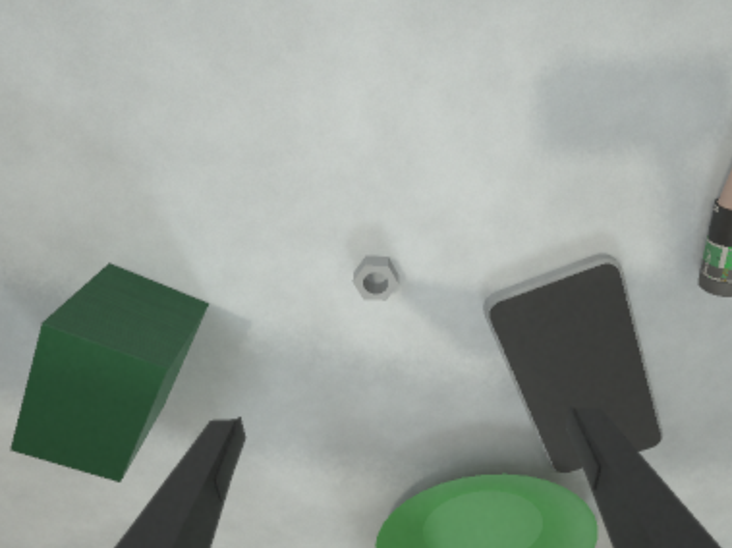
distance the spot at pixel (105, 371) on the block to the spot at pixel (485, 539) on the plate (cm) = 27.8
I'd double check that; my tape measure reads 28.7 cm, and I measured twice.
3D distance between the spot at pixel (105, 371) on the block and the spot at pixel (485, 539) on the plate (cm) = 28.7
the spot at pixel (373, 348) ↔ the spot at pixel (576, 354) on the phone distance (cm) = 11.3
